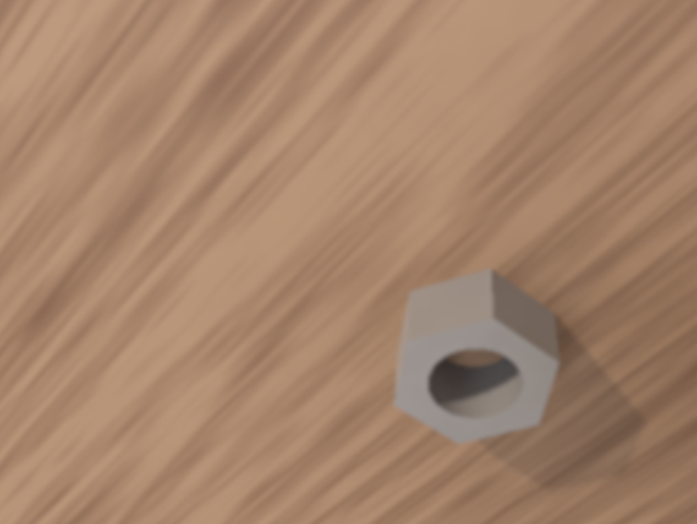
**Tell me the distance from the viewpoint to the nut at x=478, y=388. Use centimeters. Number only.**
18.6

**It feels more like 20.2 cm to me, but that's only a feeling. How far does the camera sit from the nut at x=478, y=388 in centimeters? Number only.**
18.6

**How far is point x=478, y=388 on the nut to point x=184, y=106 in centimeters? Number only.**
7

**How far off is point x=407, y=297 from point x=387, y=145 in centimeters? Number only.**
3

